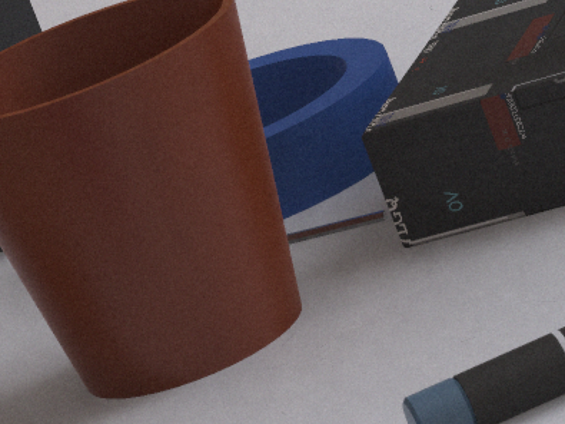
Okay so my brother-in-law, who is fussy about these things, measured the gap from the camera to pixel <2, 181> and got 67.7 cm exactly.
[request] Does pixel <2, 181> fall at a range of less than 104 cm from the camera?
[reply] yep
